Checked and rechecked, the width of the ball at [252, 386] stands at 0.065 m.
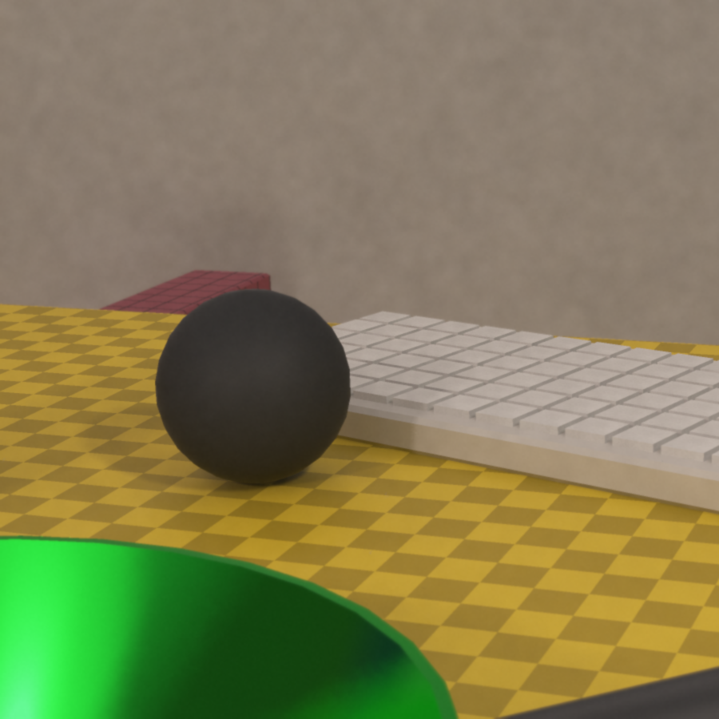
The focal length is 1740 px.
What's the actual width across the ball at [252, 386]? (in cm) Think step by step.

Real size = 6.5 cm (your figure)
Answer: 6.5 cm
